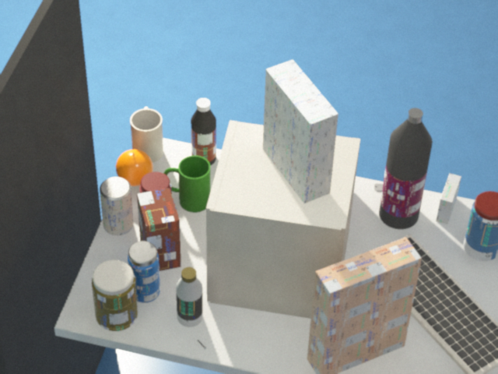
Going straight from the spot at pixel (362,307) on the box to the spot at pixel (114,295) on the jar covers 0.49 m.
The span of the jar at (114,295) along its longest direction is 0.15 m.
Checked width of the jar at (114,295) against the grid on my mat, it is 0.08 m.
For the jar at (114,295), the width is 0.08 m.
